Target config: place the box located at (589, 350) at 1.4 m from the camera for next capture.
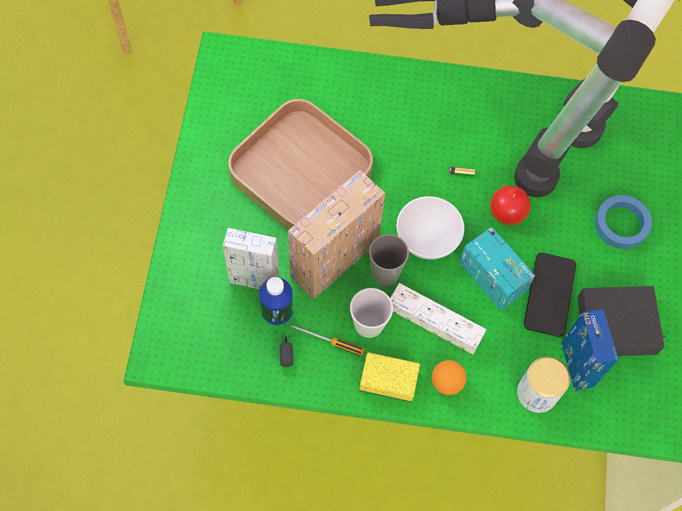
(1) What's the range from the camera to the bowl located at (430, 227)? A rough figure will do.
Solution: It's 2 m away.
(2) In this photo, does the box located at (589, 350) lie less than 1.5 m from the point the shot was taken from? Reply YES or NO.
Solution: NO.
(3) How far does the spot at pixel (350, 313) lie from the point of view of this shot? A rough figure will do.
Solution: It's 1.9 m away.
